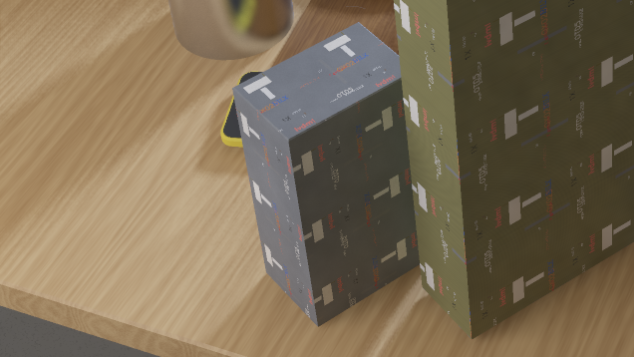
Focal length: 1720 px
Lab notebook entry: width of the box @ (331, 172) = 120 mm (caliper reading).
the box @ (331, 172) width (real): 120 mm
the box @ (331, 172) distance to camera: 1244 mm
